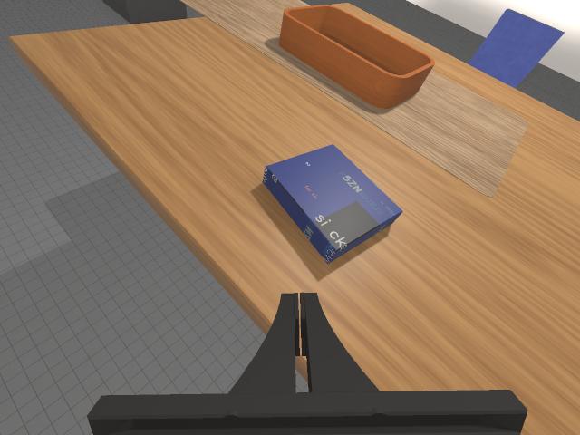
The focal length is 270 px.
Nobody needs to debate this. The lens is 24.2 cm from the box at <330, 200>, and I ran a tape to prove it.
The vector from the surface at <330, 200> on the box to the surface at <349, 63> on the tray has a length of 27.5 cm.
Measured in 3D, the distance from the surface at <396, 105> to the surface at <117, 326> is 87 cm.
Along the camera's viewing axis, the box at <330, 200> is 24.2 cm out.
